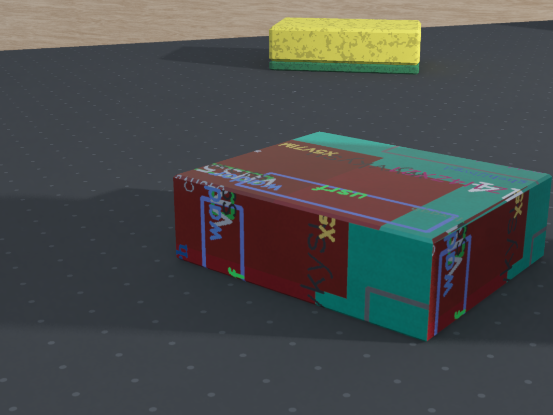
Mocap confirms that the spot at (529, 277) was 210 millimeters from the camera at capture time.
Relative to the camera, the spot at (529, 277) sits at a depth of 210 millimeters.
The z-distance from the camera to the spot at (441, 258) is 174 millimeters.
